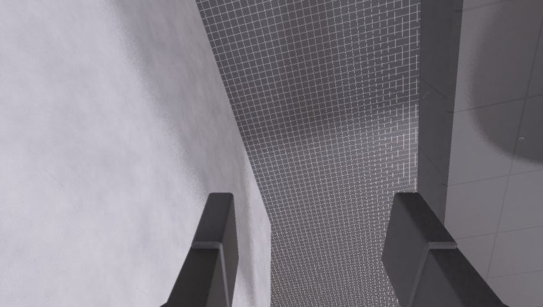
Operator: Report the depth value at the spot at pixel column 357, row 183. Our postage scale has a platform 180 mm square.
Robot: Around 1072 mm
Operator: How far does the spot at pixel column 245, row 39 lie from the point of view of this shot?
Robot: Around 815 mm
